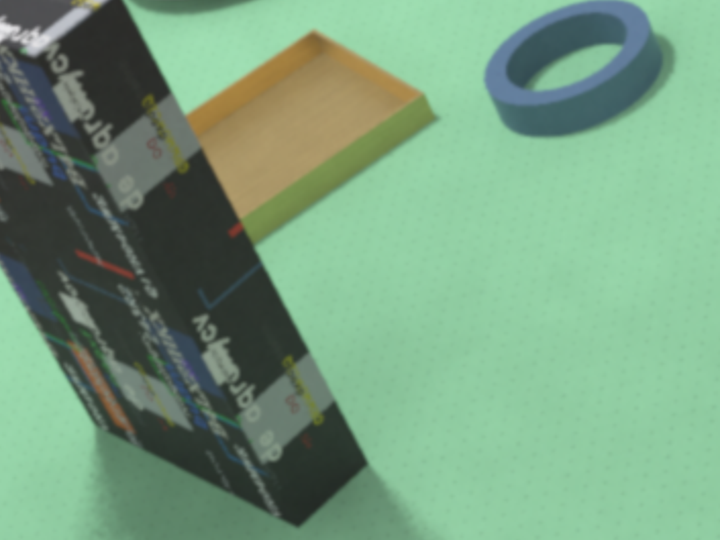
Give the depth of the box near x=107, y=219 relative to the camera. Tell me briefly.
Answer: Roughly 4.3 feet.
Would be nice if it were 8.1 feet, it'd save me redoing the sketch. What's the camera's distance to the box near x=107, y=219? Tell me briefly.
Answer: 4.3 feet or so.
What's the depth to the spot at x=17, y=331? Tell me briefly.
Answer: Estimated at 5.4 feet.
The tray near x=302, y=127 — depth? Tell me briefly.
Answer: 5.6 feet, roughly.
